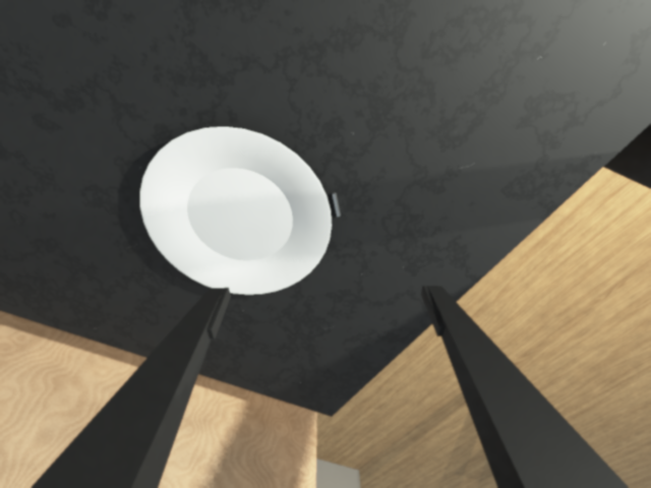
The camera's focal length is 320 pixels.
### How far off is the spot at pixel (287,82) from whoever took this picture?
331 mm

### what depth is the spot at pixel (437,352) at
1640 mm

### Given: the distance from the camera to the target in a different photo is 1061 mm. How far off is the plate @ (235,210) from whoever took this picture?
406 mm

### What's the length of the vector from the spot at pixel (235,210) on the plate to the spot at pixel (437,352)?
1534 mm

